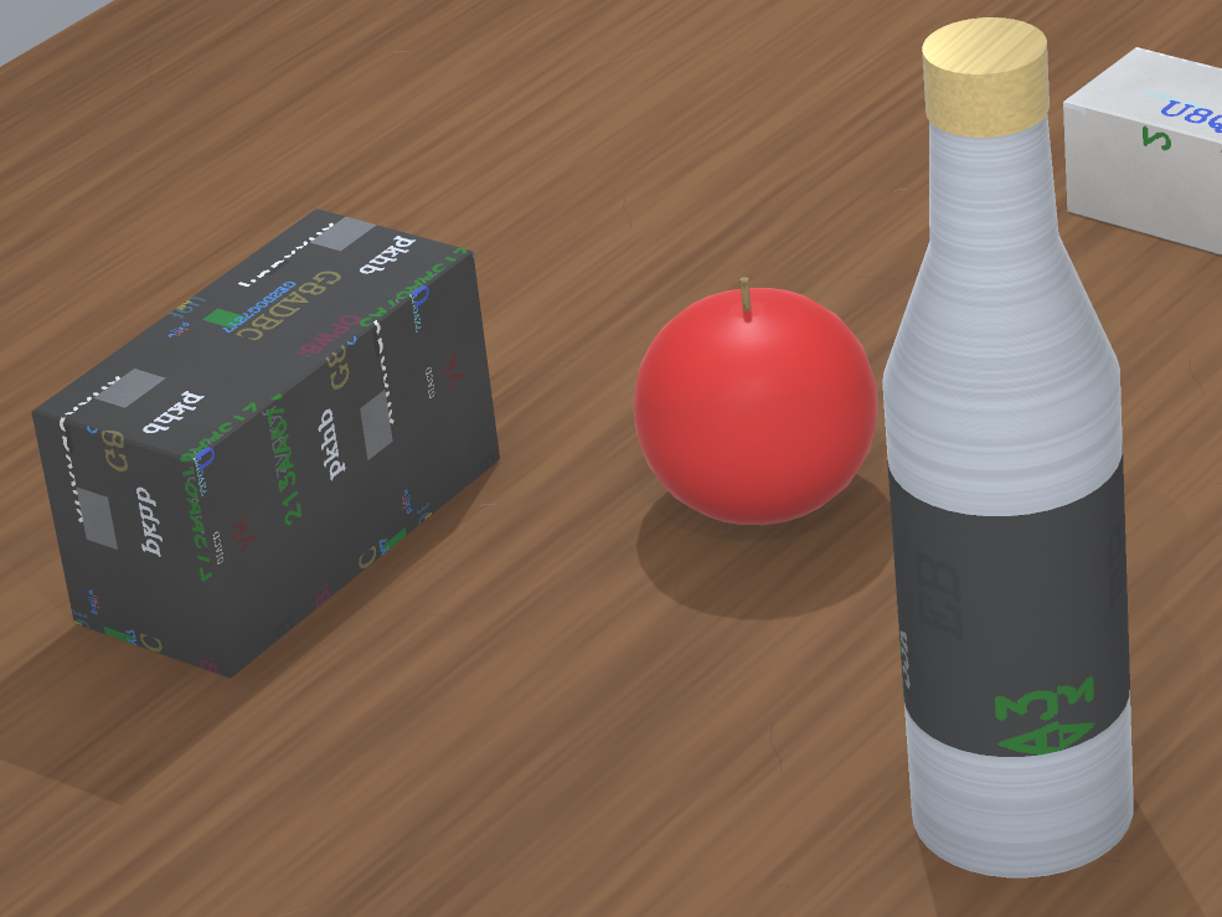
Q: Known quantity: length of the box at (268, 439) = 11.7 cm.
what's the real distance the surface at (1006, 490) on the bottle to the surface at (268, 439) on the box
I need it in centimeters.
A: 19.6 cm
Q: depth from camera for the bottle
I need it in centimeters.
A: 78.3 cm
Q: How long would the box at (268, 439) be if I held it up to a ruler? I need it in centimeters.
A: 11.7 cm
